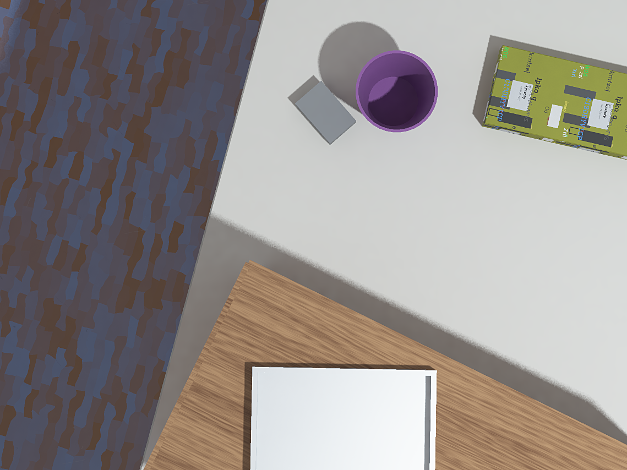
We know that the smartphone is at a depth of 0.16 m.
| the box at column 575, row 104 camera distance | 2 m |
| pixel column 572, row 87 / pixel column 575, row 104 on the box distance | 0.02 m |
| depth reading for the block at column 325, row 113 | 2.02 m |
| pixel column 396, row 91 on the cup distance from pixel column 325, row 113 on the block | 0.08 m |
